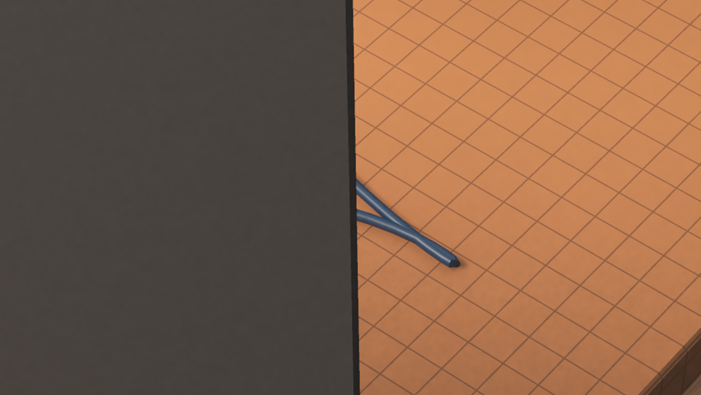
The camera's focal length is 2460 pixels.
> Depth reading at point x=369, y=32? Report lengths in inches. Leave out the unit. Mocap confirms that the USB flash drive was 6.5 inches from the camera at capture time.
40.1
